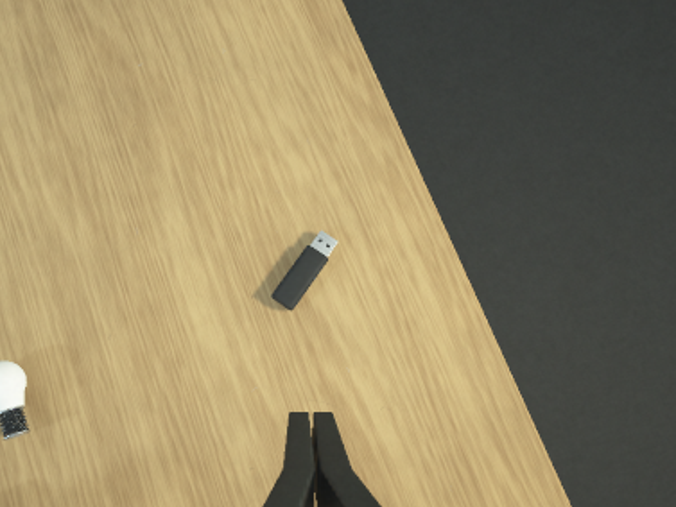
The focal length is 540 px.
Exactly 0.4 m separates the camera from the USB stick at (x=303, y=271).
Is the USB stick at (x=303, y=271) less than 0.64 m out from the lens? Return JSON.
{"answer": true}
